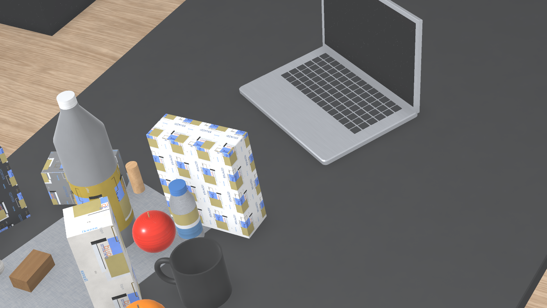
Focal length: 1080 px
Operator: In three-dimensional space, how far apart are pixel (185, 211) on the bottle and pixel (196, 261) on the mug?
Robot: 9 cm.
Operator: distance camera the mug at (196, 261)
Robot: 179 cm.
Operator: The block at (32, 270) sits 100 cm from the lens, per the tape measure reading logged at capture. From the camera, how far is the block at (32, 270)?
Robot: 100 cm.
